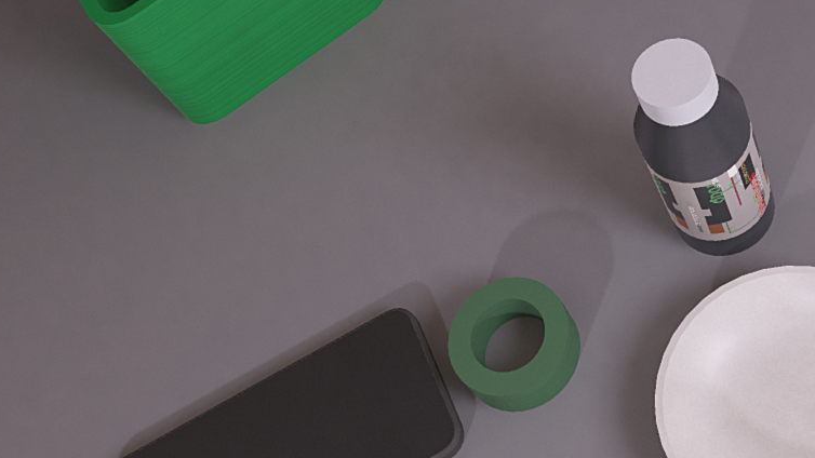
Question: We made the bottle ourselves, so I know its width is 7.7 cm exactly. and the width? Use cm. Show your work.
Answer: Real size = 7.7 cm, as given
Answer: 7.7 cm
